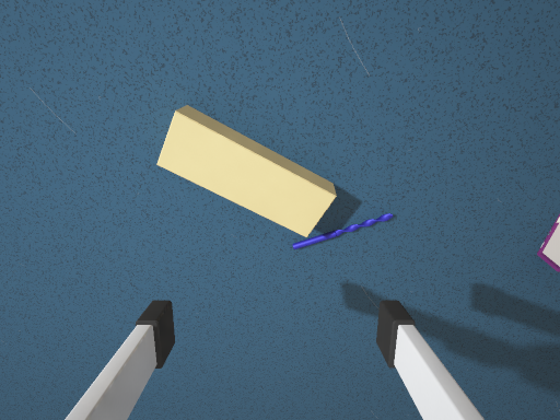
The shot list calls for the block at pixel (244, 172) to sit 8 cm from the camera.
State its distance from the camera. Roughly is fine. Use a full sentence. The z-distance from the camera to the block at pixel (244, 172) is 16 cm.
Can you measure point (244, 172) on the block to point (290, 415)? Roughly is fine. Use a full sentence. Measured in 3D, the distance from point (244, 172) on the block to point (290, 415) is 29 cm.
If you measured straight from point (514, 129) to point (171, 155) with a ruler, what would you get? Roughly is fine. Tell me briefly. The 3D distance between point (514, 129) and point (171, 155) comes to 19 cm.
